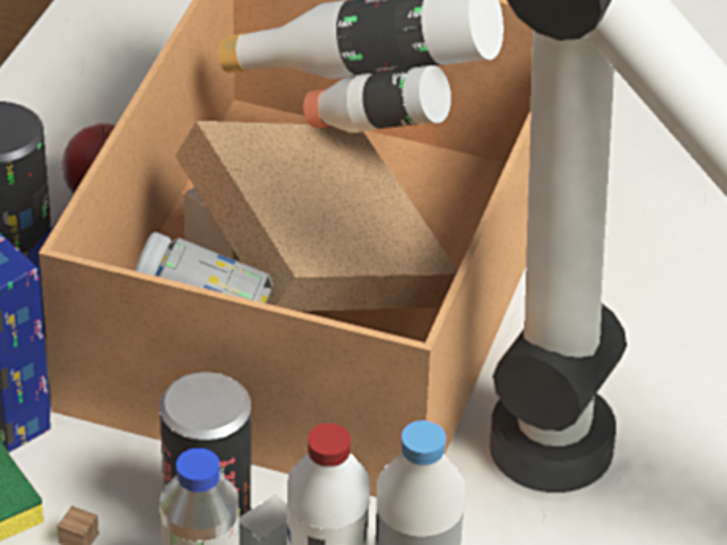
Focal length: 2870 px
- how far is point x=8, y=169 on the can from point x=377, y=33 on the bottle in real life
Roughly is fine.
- 0.3 m
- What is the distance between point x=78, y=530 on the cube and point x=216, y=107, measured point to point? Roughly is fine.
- 0.5 m
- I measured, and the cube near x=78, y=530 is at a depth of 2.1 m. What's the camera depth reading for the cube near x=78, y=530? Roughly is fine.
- 2.1 m
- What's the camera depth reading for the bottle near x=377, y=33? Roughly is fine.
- 2.2 m
